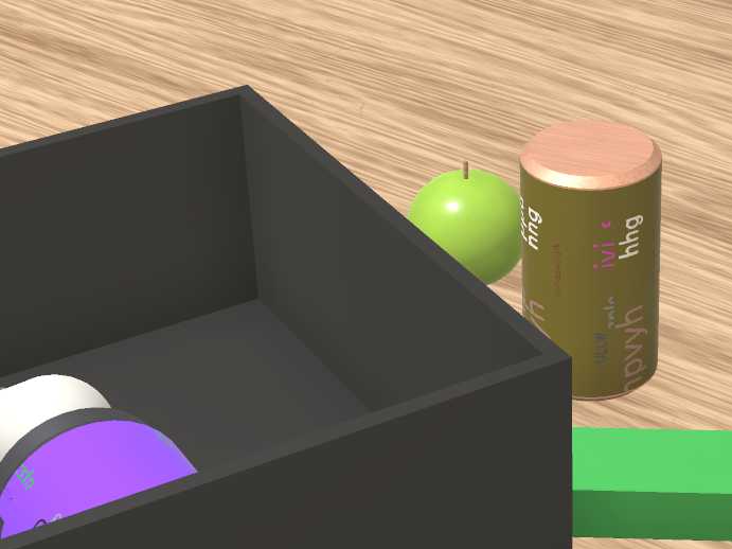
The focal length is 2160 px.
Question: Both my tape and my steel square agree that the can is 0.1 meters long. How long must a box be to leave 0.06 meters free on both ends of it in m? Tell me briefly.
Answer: It works out to 0.22 meters.

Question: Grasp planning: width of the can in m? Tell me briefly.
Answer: 0.05 meters wide.

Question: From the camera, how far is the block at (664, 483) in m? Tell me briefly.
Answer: 0.7 meters.

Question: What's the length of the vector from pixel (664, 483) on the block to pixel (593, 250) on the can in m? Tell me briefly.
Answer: It comes to 0.09 meters.

